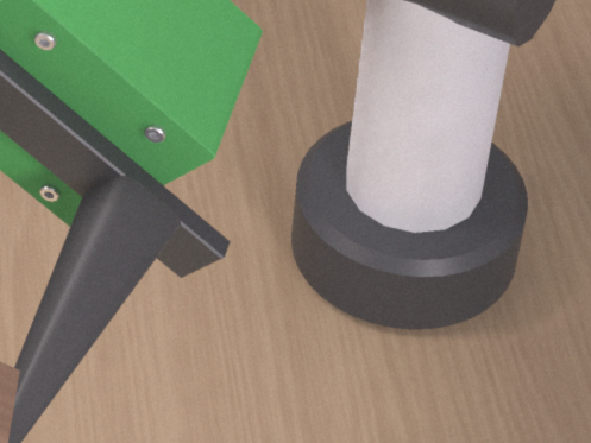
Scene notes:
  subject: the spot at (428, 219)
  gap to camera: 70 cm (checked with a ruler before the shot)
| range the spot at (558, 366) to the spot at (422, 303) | 5 cm. |
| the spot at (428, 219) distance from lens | 70 cm. |
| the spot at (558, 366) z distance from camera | 71 cm. |
